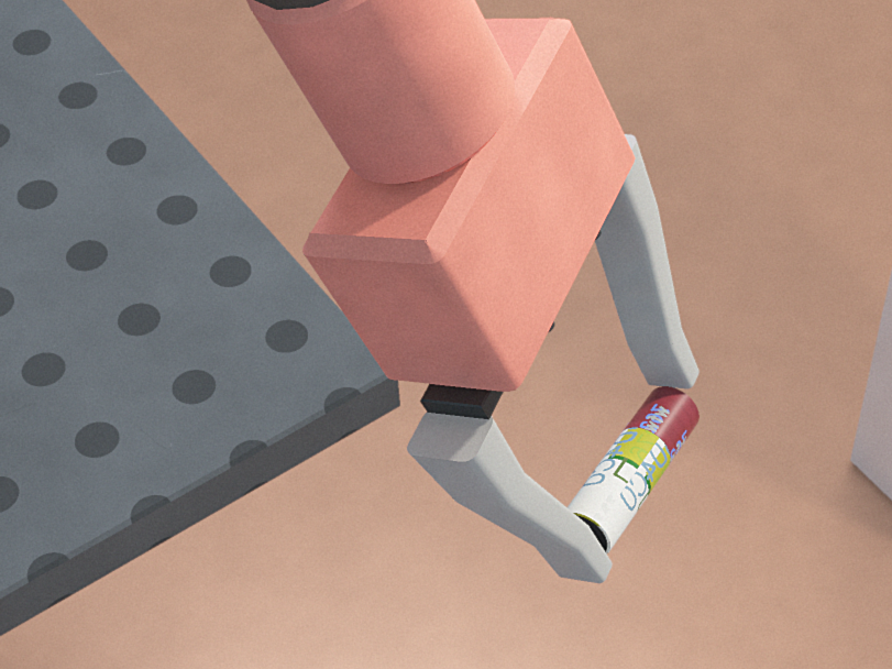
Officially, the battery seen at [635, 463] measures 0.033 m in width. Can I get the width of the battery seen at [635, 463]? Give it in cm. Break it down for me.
True size ≈ 3.3 cm (given)
There's nothing to calculate: the width is 3.3 cm.
